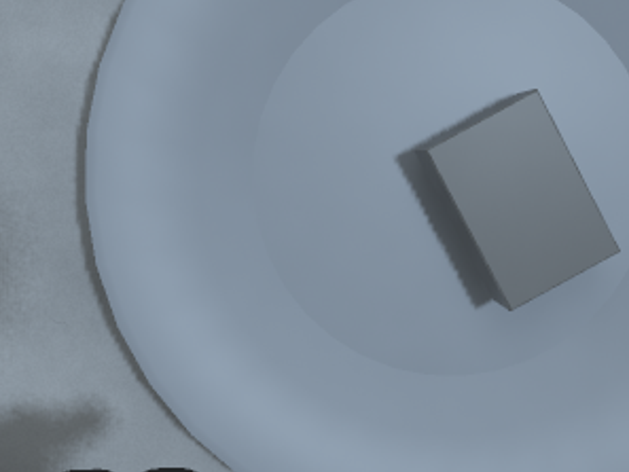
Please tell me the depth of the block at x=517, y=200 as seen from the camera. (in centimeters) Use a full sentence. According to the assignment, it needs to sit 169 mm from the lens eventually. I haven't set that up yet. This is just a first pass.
The camera is separated from the block at x=517, y=200 by 23.5 centimetres.
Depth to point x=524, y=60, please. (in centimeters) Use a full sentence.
Relative to the camera, point x=524, y=60 sits at a depth of 25.2 centimetres.
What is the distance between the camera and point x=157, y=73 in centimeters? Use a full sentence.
The distance between the lens and point x=157, y=73 is 23.7 centimetres.
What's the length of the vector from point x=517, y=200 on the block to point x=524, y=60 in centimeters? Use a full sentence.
A straight line from point x=517, y=200 on the block to point x=524, y=60 would be 4.5 centimetres long.
